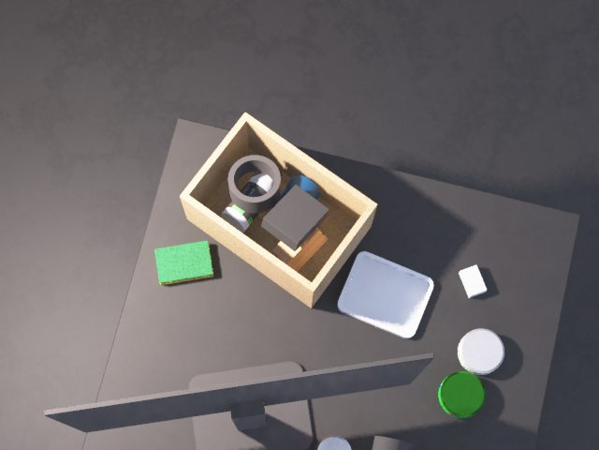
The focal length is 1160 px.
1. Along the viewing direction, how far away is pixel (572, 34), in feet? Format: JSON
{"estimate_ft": 10.9}
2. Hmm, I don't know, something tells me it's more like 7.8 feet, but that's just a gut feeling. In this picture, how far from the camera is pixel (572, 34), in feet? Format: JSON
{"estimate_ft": 10.9}
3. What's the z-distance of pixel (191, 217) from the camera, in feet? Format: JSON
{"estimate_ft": 7.3}
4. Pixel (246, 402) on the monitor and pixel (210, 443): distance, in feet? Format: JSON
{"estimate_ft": 0.9}
